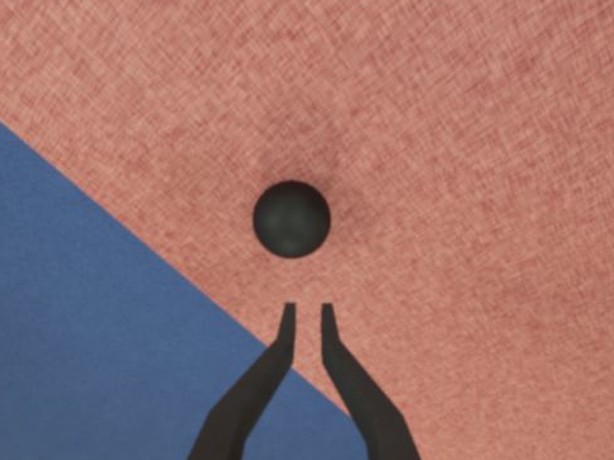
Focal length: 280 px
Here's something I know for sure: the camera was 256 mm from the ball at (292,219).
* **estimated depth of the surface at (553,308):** 380 mm
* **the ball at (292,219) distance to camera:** 256 mm
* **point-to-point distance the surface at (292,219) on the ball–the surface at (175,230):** 187 mm
